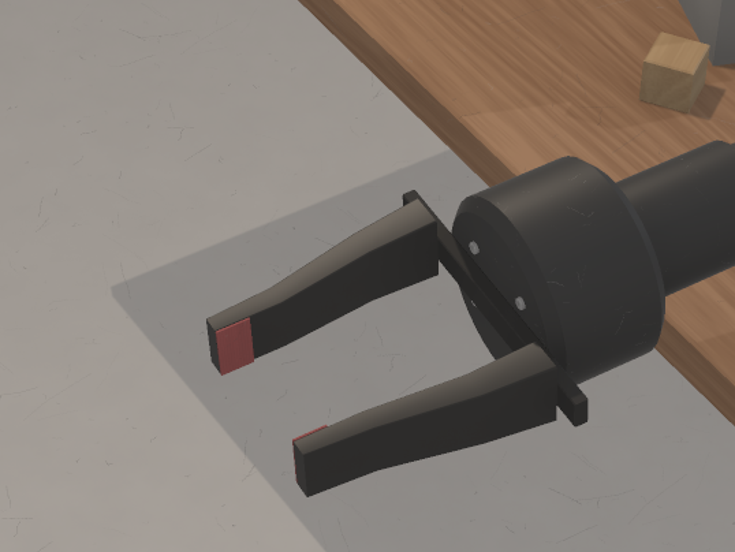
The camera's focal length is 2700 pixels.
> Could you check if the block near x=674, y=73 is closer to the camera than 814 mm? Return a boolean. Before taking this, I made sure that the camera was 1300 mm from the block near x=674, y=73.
false
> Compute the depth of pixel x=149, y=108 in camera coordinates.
approx. 2134 mm
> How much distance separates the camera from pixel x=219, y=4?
approx. 2236 mm
